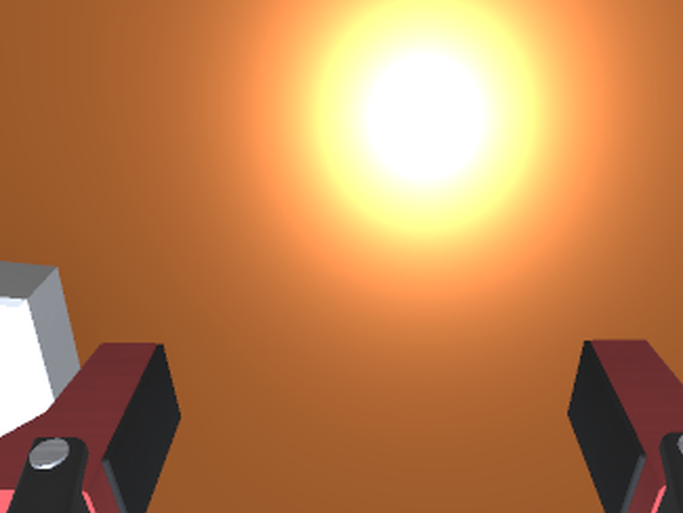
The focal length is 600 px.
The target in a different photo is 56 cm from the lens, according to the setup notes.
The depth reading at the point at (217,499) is 14 cm.
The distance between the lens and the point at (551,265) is 10 cm.
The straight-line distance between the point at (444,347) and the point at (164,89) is 7 cm.
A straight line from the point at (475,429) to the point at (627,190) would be 6 cm long.
